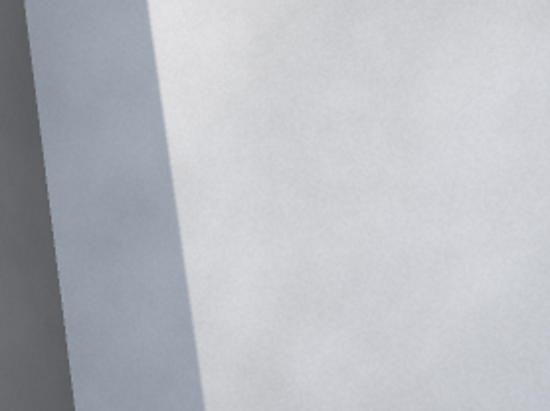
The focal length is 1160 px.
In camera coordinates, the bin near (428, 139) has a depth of 261 mm.
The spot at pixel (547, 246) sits 246 mm from the camera.
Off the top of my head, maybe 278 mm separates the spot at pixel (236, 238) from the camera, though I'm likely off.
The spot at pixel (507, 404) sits 244 mm from the camera.
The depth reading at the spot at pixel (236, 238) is 277 mm.
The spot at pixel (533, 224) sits 248 mm from the camera.
